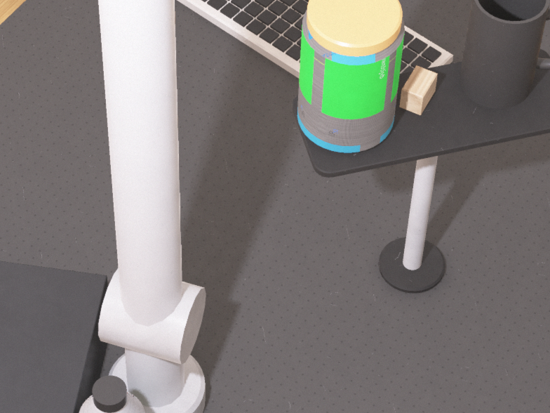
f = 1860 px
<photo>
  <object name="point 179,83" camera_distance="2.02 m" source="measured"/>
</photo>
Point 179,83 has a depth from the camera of 2.02 m.
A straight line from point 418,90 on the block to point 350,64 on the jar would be 0.13 m long.
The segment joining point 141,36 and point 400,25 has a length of 0.31 m.
